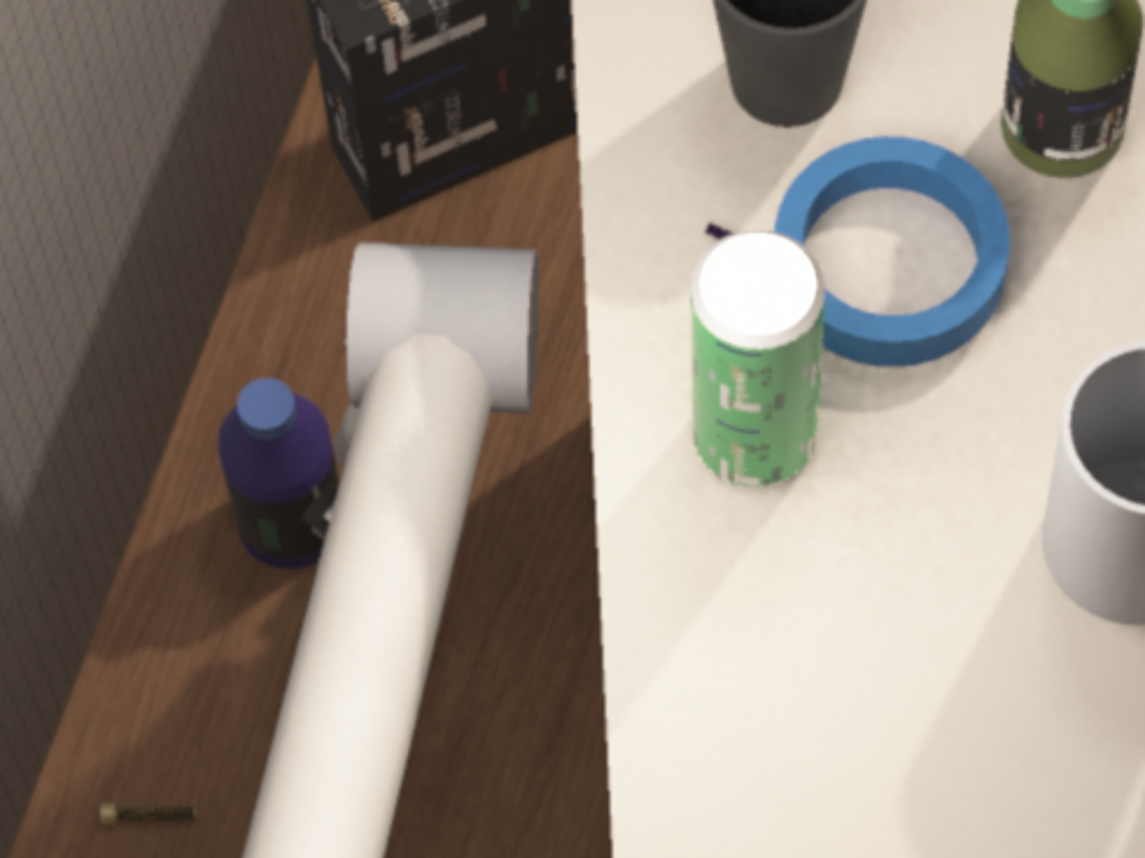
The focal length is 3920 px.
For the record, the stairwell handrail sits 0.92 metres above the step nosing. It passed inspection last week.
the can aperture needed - 0.05 metres
